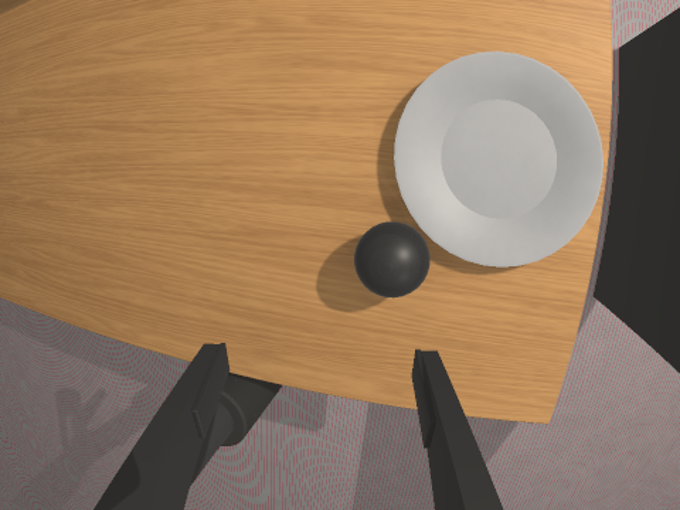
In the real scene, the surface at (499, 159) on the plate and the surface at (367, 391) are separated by 27.1 cm, point to point.
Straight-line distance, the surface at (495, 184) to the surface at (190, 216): 31.6 cm.
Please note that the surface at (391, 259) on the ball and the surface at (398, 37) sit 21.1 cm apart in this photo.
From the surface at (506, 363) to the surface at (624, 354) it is 88.3 cm.
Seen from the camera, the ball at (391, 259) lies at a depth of 32.5 cm.
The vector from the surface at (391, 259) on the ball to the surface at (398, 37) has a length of 21.1 cm.
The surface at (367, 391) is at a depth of 42.6 cm.
